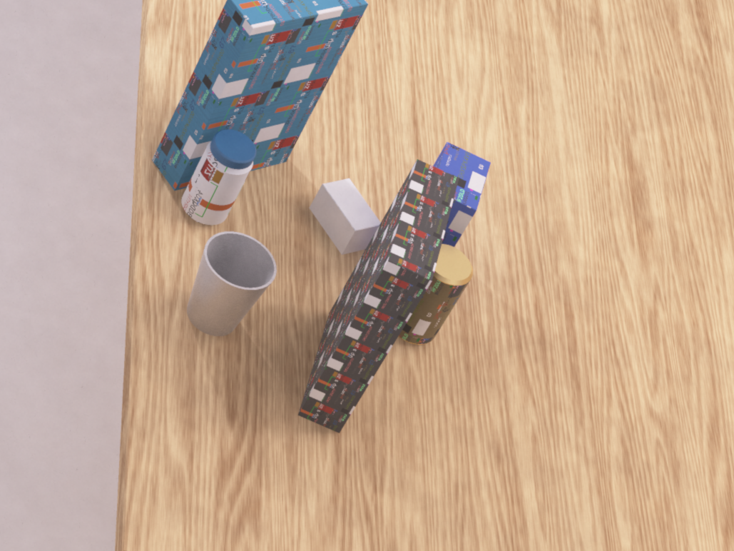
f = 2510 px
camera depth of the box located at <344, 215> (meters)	3.13
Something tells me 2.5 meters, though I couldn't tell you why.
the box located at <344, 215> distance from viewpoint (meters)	3.13
